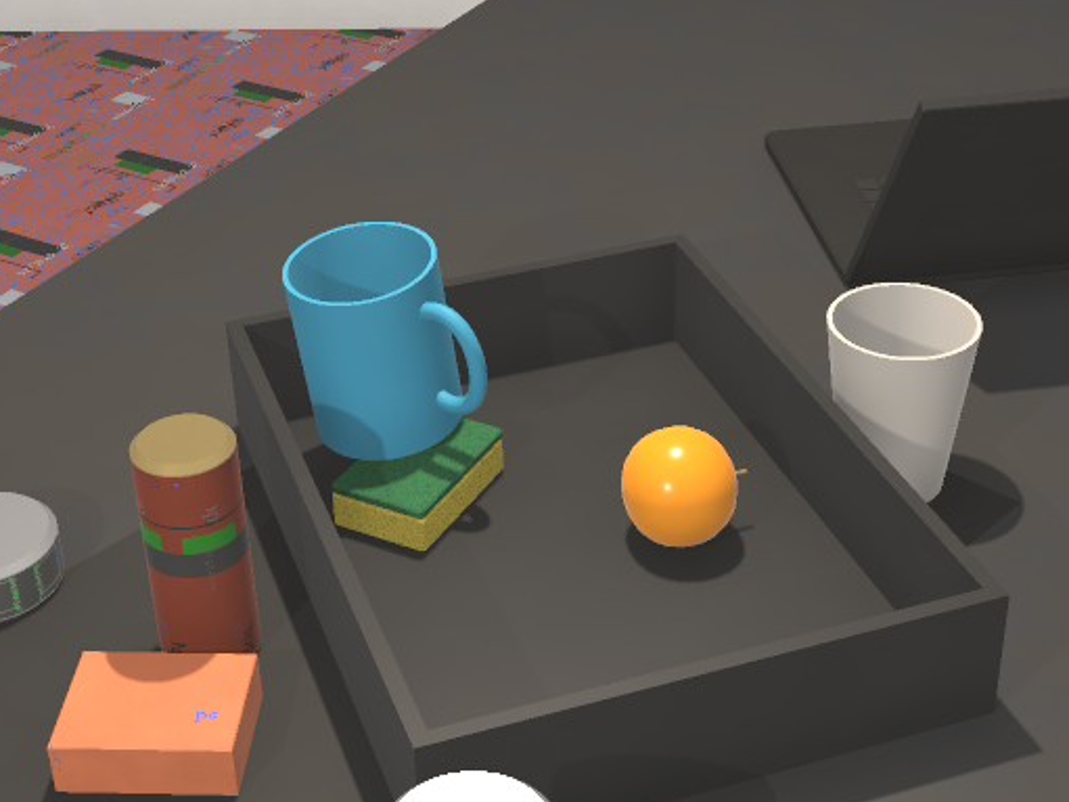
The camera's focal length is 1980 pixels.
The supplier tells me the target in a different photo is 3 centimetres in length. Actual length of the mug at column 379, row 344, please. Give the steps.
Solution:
Distance from the camera ≈ 114.3 cm
Edges: (360, 222), (414, 452)
Size in the image = √((414 - 360)² + (452 - 222)²) = 236 px
Real size = distance from the camera · size in the image / focal length = 114.3 · 236 / 1980 = 13.6 cm
